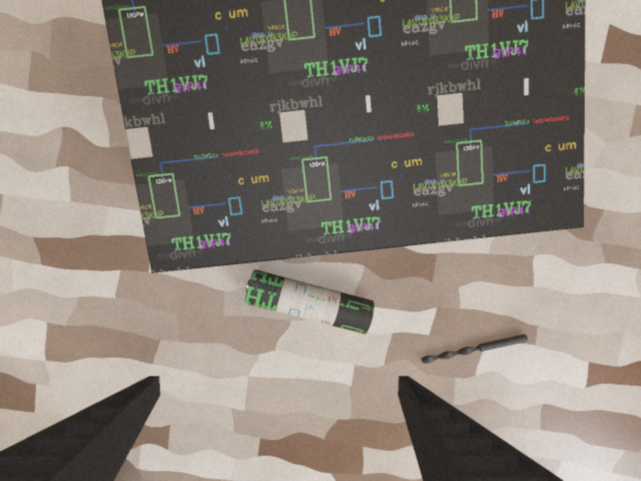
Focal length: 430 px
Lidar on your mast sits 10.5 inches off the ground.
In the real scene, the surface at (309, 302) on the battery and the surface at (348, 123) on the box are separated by 3.9 inches, point to point.
